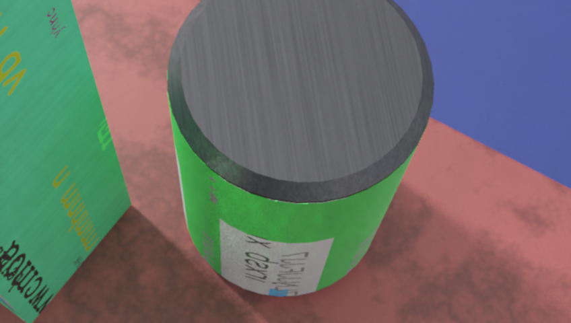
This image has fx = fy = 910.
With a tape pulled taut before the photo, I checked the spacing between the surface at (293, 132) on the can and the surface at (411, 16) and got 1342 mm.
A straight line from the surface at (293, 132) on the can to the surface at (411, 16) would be 1342 mm long.
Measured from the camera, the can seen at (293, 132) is 293 mm away.
